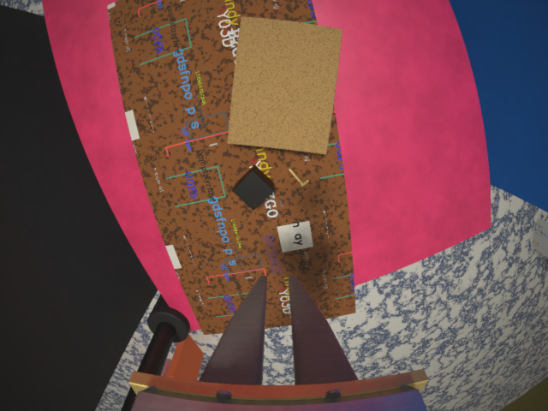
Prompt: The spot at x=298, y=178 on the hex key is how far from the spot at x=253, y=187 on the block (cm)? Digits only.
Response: 7.4

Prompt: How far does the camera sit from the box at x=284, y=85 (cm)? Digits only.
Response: 34

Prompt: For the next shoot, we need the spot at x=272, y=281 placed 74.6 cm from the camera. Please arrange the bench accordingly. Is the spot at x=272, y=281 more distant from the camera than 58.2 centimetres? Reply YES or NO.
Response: NO

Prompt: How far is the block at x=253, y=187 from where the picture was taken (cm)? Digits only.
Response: 37.7

